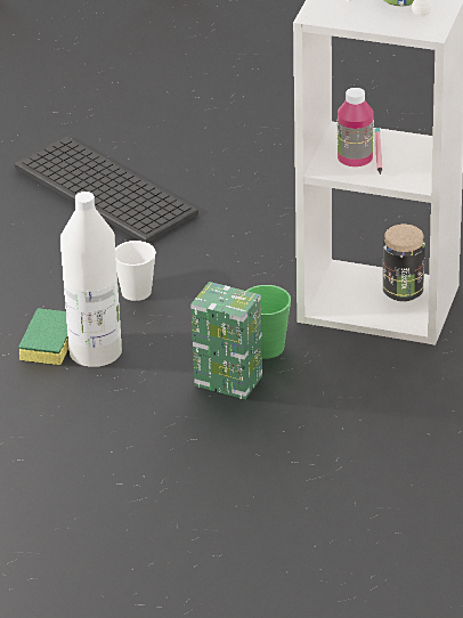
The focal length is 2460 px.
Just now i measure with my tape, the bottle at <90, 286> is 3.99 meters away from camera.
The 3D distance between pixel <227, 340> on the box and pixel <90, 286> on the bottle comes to 0.24 meters.
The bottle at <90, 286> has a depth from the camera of 3.99 meters.
